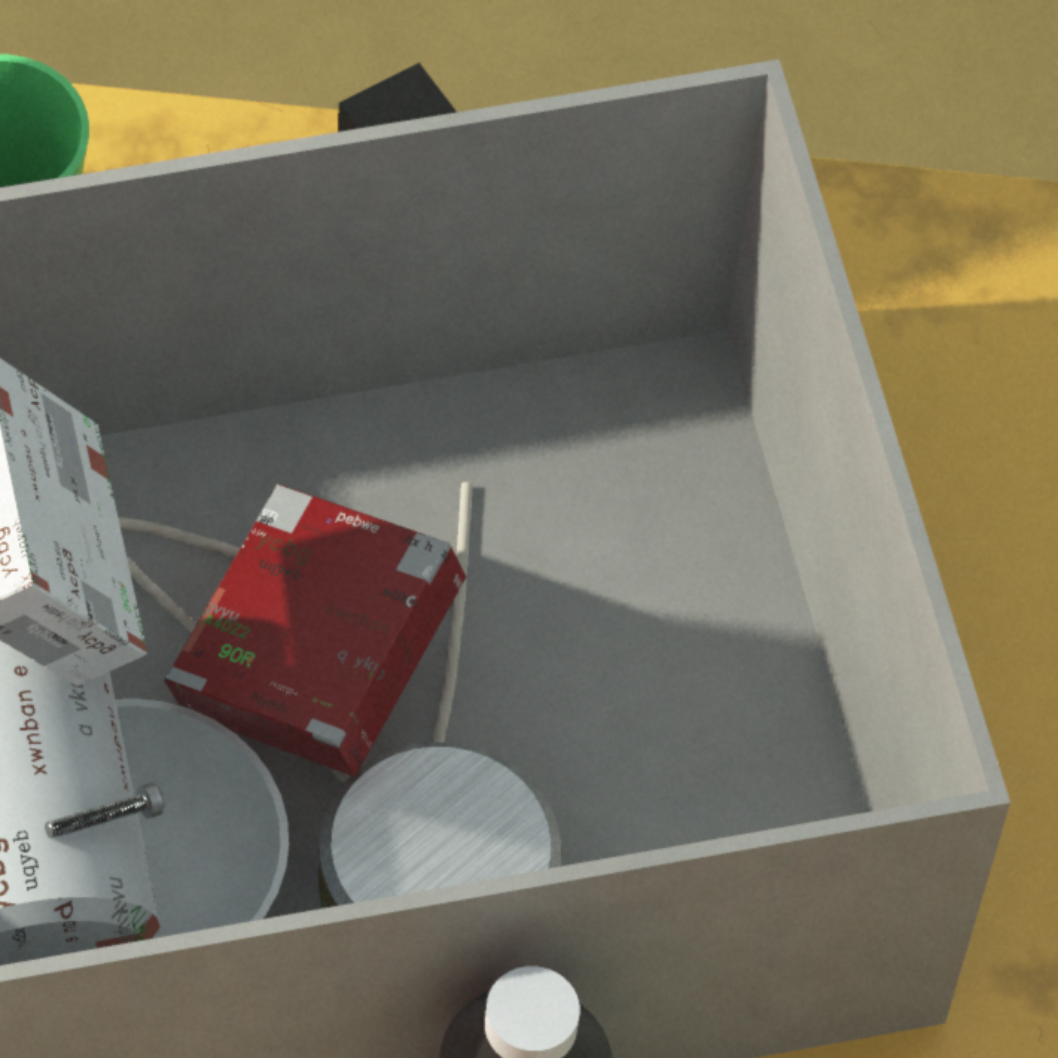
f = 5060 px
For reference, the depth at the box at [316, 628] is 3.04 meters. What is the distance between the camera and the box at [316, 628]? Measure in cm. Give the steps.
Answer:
Distance from the camera = 304.0 cm, as given
No estimate is needed, so the answer is 304.0 cm.
